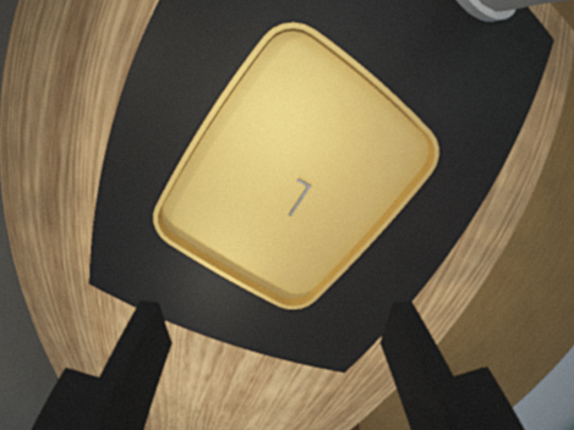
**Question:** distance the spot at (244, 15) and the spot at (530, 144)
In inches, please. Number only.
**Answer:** 13.5

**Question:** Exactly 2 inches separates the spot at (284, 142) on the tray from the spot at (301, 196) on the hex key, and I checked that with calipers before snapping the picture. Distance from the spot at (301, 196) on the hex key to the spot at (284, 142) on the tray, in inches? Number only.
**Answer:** 2

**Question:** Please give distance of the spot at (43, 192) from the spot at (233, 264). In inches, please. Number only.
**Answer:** 9.9

